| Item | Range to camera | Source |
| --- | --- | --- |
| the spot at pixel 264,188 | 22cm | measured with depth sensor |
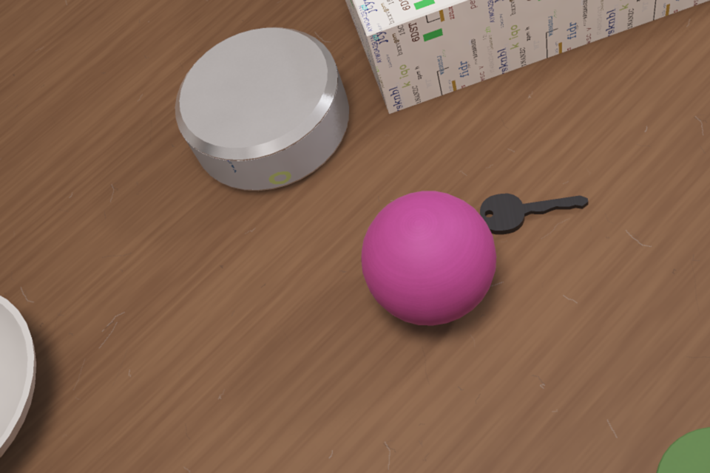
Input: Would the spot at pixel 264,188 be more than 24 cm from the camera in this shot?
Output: No
